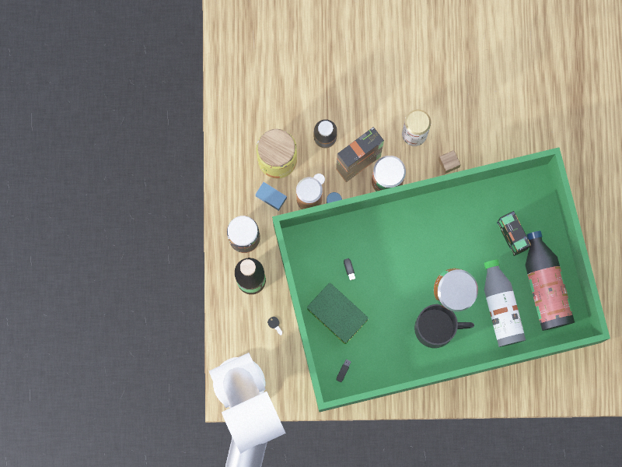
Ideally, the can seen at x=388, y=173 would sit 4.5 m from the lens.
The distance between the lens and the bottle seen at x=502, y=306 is 3.83 m.
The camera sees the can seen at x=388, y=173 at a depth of 3.8 m.
